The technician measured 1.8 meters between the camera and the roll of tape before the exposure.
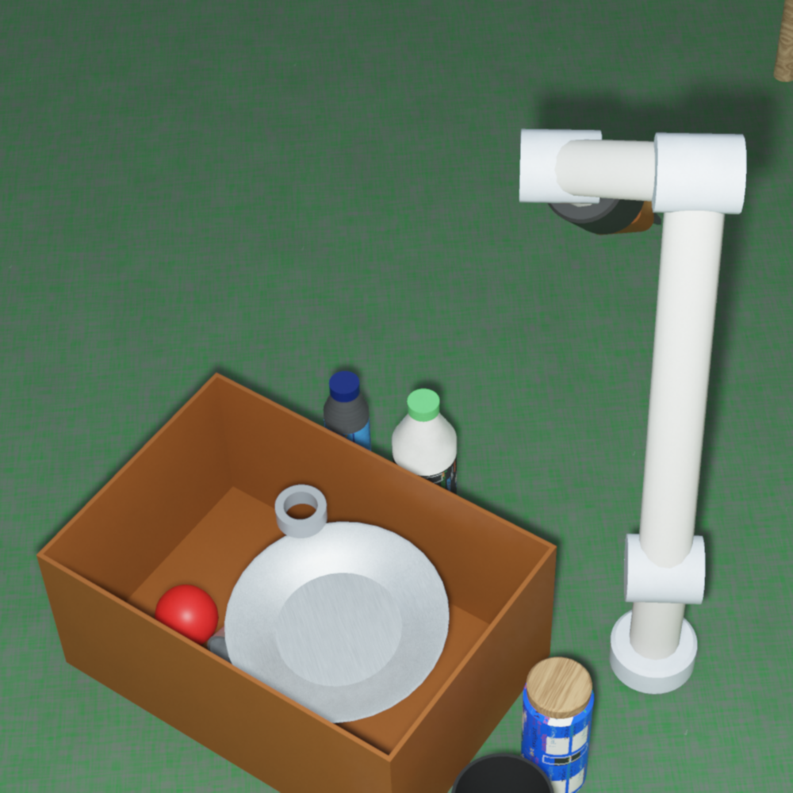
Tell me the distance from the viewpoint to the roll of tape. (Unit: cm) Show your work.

Depth ≈ 180.0 cm (your figure)
Answer: 180.0 cm
